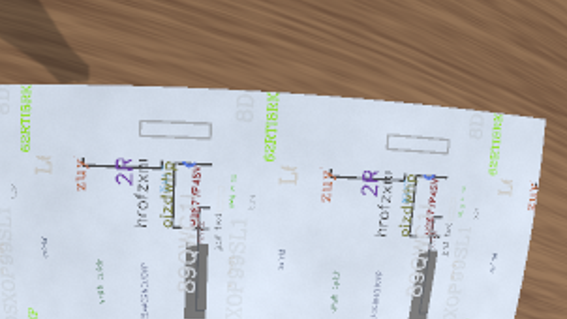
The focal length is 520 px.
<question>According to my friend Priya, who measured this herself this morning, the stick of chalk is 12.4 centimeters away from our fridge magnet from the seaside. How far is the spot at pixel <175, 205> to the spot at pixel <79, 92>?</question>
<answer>approximately 7.2 centimeters</answer>
